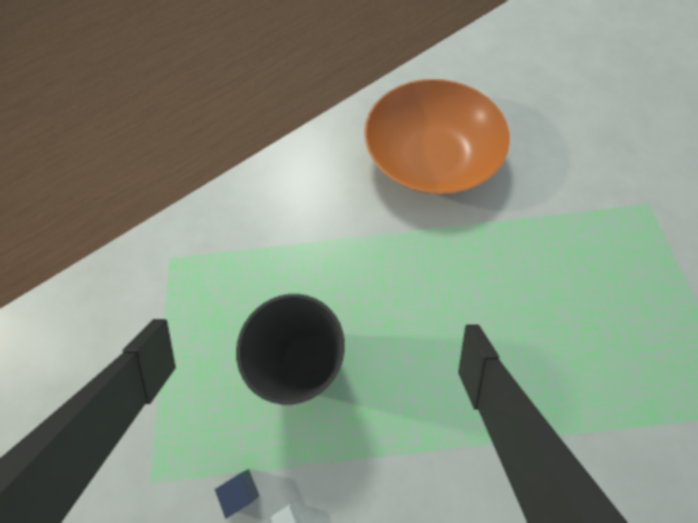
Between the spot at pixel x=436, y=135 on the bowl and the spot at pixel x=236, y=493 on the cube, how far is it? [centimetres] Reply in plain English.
Looks like 44.3cm.

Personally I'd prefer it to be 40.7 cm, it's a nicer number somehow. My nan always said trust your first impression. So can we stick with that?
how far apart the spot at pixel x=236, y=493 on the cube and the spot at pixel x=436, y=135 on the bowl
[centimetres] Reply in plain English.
approx 44.3cm

